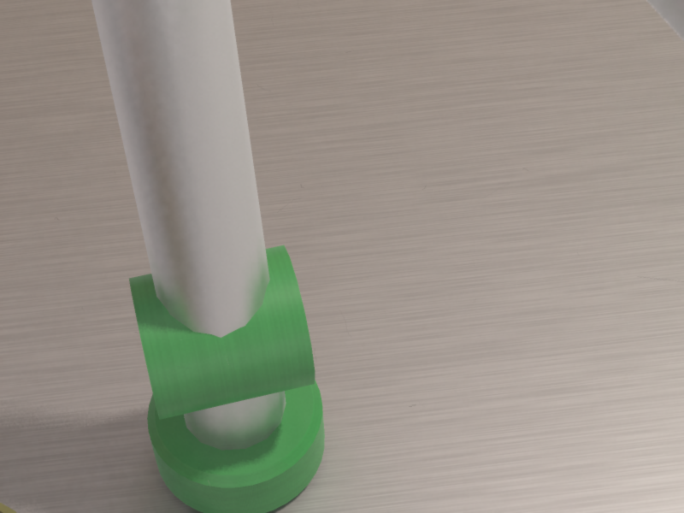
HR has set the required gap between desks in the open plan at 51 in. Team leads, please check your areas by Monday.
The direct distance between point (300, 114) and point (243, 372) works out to 10.9 in.
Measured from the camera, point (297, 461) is 23.1 in away.
